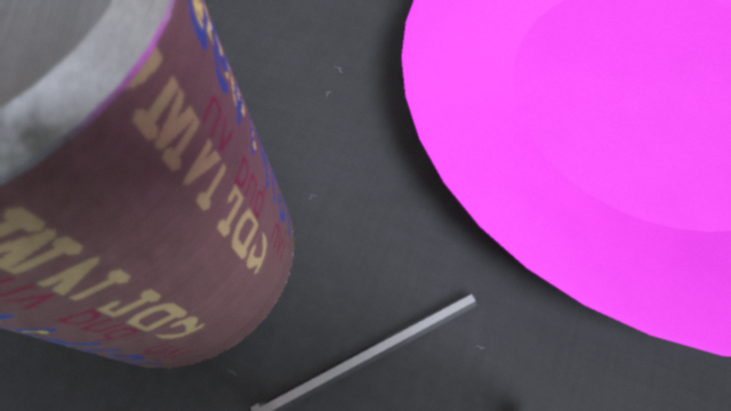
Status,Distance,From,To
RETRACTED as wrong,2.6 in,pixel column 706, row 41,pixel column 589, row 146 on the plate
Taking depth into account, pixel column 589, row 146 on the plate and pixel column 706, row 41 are 2.9 in apart.
